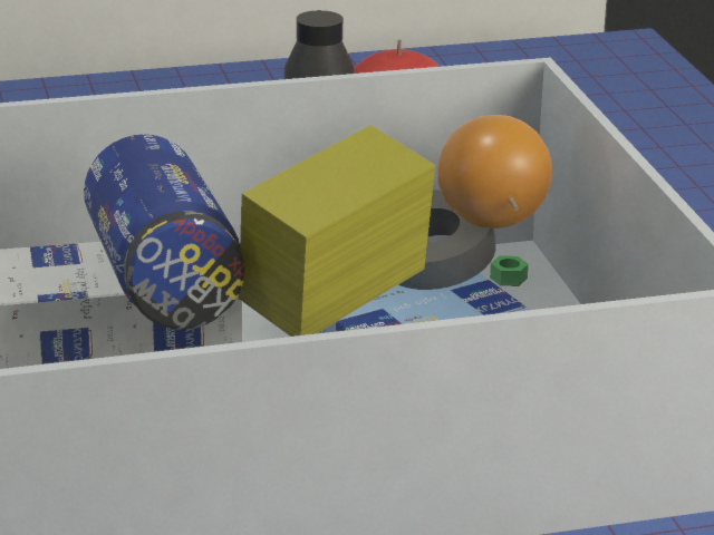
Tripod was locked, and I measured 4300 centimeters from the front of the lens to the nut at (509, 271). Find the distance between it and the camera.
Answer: About 117.8 centimeters, going by the photo. Is 4300 centimeters a typo?
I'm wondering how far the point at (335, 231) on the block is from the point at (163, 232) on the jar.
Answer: 8 centimeters
